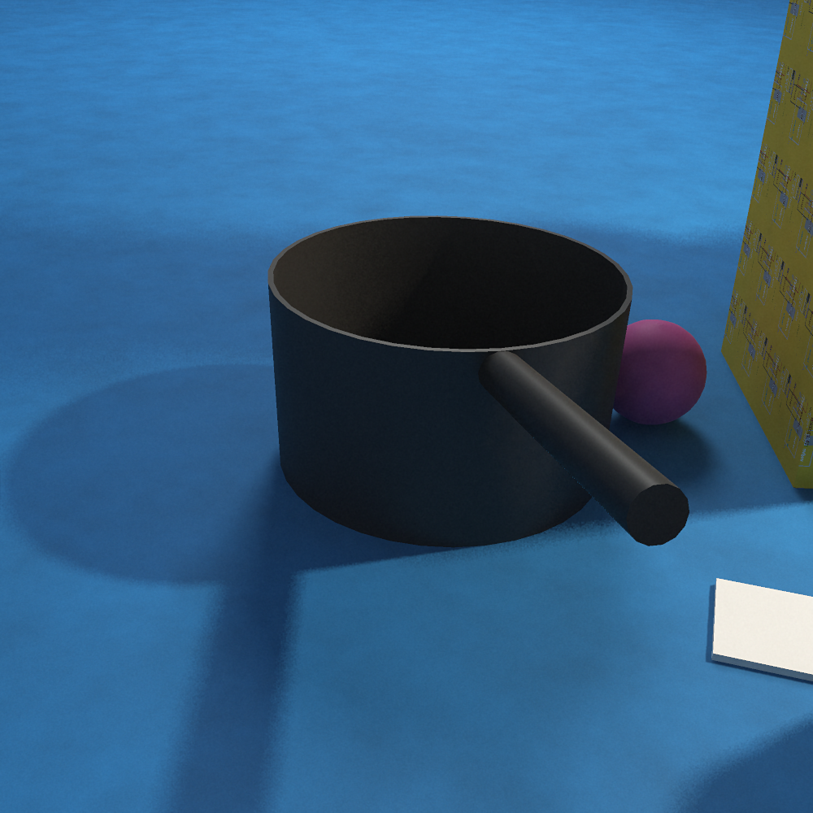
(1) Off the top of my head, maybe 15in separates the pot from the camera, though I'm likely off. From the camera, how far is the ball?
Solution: 24.1in
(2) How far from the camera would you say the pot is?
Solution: 19.4in
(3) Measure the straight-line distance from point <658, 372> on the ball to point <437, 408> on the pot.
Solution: 7.2in
